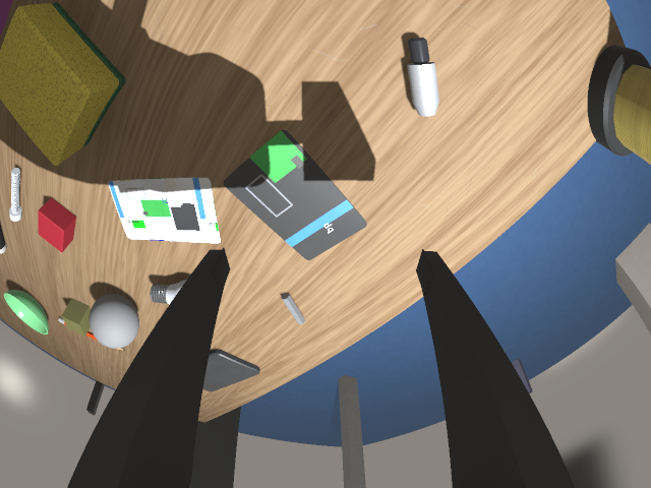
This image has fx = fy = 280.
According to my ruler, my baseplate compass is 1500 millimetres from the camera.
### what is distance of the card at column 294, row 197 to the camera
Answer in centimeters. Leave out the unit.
17.4

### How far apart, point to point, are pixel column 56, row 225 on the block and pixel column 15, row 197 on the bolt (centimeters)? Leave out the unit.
7.6

